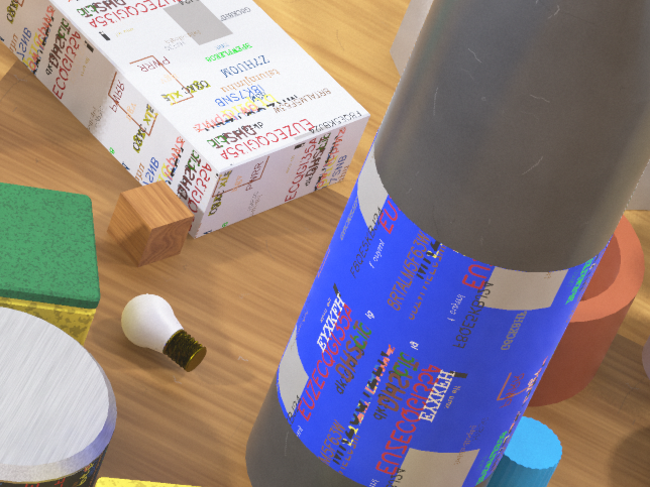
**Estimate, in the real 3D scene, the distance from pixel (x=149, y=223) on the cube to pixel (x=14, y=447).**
154 mm

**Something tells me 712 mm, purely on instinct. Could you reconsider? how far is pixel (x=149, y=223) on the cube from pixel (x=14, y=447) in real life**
154 mm

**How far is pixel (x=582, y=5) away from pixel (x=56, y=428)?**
250 mm

